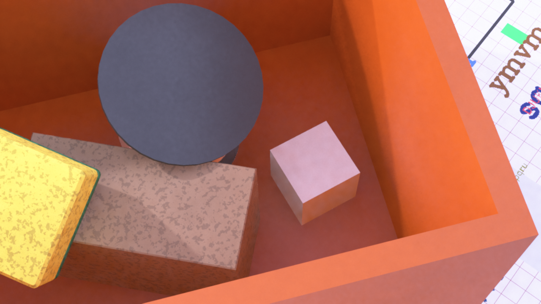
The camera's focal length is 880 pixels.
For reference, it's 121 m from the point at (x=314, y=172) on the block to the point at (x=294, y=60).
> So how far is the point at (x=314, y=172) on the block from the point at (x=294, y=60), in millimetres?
That 121 m doesn't fit this picture. I'd estimate 121mm.
